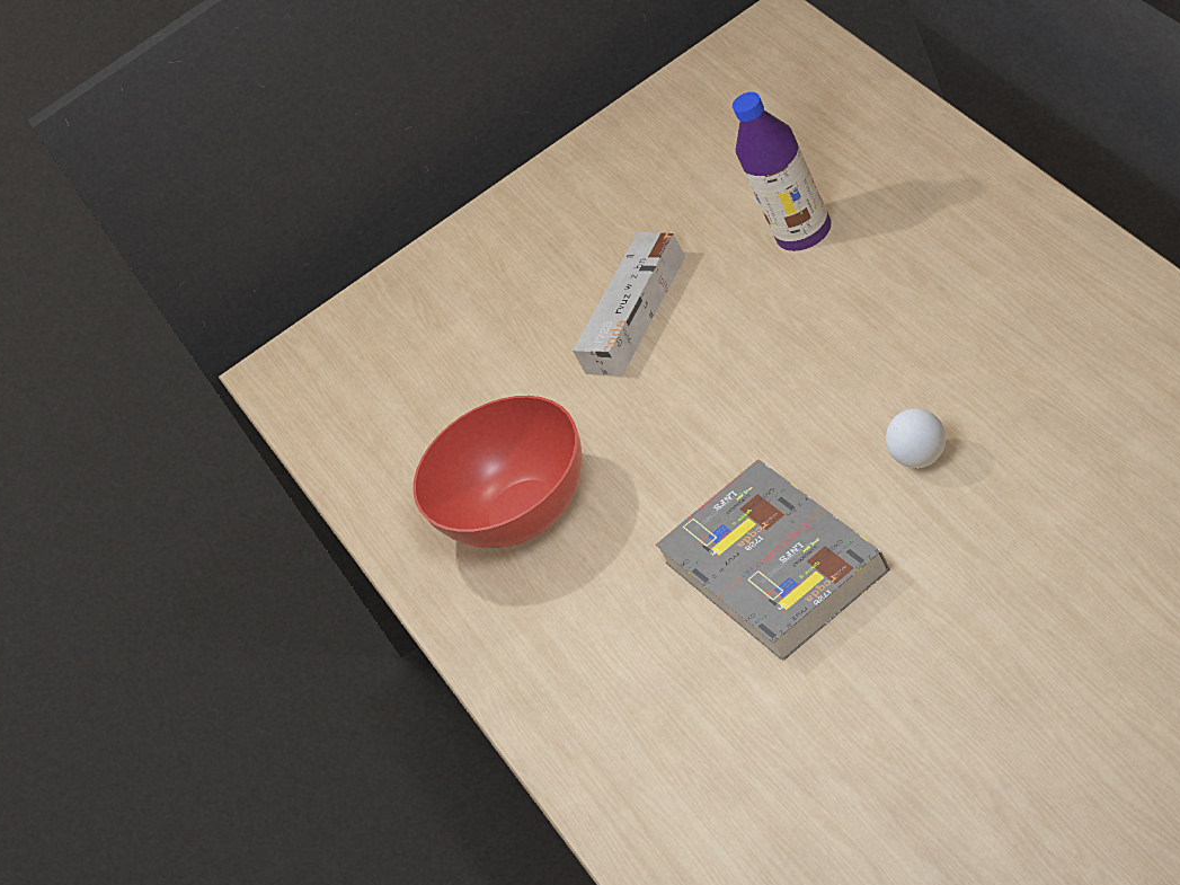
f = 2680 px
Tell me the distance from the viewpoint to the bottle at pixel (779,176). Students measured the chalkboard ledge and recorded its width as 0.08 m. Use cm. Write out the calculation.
Physical span ≈ 6.0 cm
Opposite edges: (750, 182), (803, 158)
Apparent span = sqrt((803 - 750)^2 + (182 - 158)^2) = 58 px
Distance = focal length * physical span / apparent span = 2680 * 6.0 / 58 = 277.2 cm
